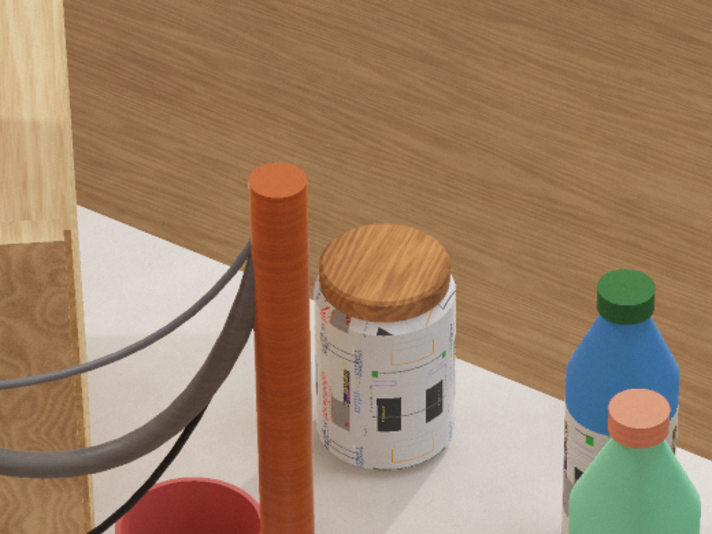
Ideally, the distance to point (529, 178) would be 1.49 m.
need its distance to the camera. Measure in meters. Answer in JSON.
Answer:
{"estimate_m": 3.48}
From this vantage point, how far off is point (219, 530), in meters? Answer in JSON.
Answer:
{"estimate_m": 2.14}
